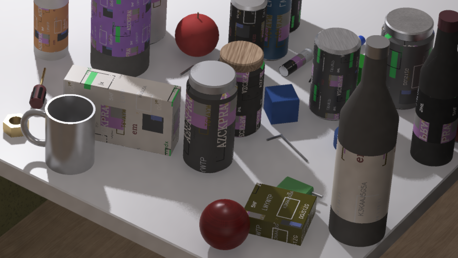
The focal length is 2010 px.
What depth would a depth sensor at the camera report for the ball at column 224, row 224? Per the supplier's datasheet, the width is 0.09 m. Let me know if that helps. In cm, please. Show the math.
Actual size = 9.0 cm (from the question)
Opposite edges: (206, 206), (242, 242)
Size in the image = sqrt((242 - 206)^2 + (242 - 206)^2) = 51 px
Depth = focal length * actual size / size in the image = 2010 * 9.0 / 51 = 354.7 cm
